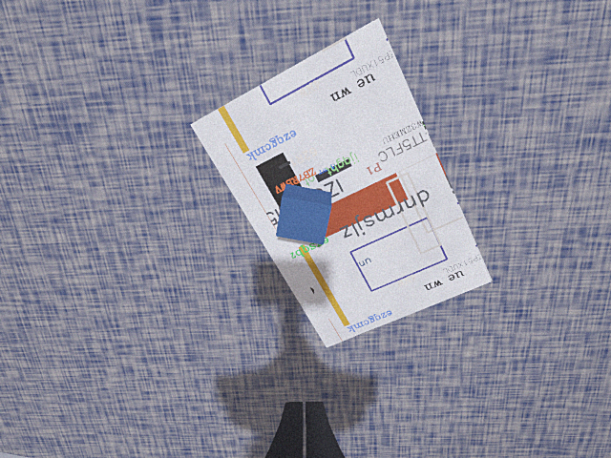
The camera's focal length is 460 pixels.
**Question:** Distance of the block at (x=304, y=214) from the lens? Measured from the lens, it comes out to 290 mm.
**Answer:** 290 mm

